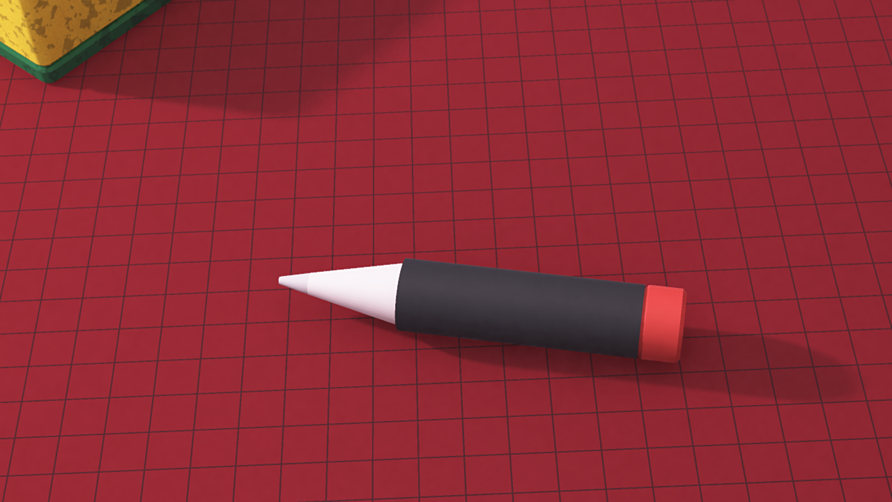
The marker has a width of 18 mm.
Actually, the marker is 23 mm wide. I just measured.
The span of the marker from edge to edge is 23 mm.
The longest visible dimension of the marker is 131 mm.
